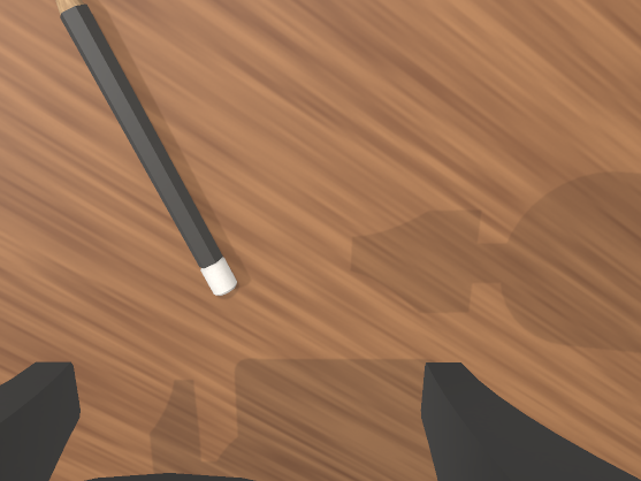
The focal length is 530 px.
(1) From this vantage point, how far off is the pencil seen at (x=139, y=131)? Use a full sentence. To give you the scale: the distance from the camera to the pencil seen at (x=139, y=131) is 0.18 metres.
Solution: The pencil seen at (x=139, y=131) sits 0.18 metres from the camera.
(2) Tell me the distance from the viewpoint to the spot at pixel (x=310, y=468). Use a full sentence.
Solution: Relative to the camera, the spot at pixel (x=310, y=468) sits at a depth of 0.24 metres.
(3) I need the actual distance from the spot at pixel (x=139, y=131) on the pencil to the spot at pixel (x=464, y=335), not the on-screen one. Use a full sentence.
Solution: Going straight from the spot at pixel (x=139, y=131) on the pencil to the spot at pixel (x=464, y=335) covers 0.15 metres.
